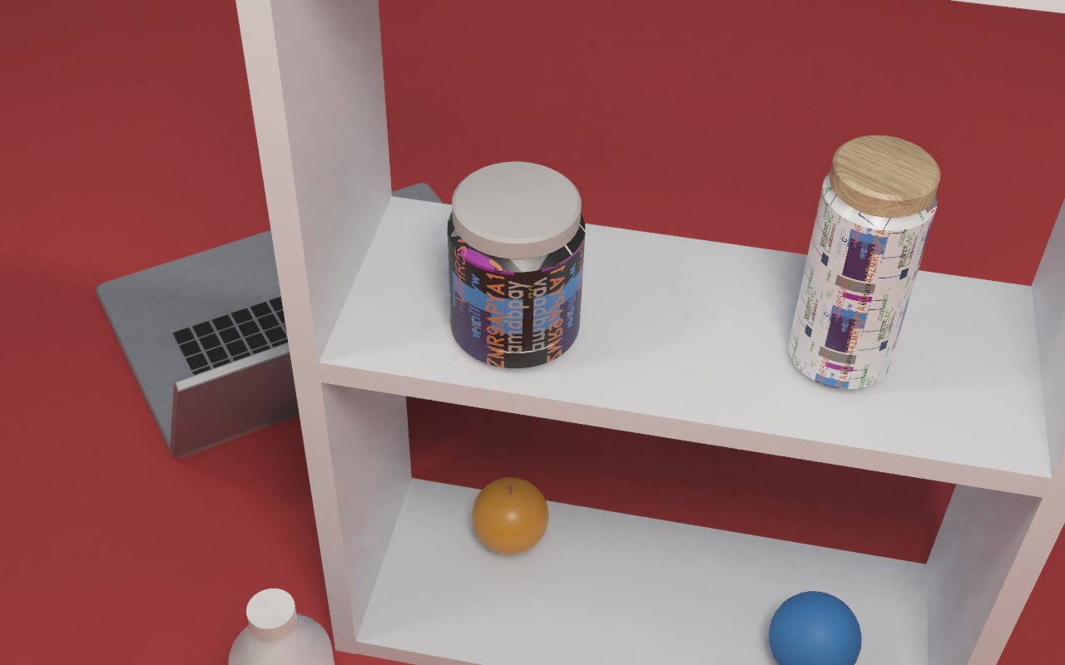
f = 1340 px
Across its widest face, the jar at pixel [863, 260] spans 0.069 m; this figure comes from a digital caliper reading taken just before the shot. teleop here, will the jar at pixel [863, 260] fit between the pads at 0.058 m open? No.
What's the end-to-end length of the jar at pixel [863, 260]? It's 0.177 m long.
